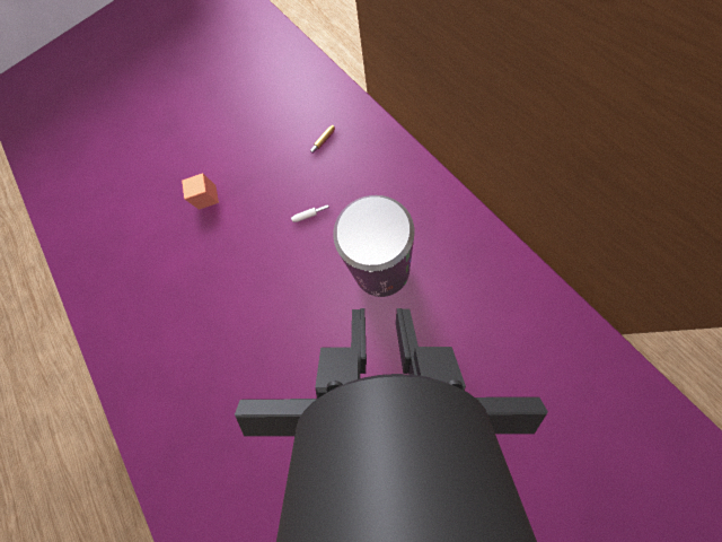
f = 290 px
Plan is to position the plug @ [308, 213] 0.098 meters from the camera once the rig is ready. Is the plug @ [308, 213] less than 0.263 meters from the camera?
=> no
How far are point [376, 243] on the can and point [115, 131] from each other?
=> 0.512 meters
